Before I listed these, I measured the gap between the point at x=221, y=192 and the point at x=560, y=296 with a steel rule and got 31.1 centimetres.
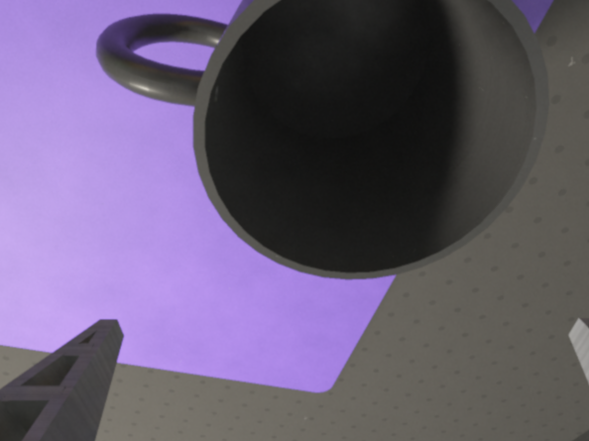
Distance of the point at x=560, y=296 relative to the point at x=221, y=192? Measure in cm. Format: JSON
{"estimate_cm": 31.1}
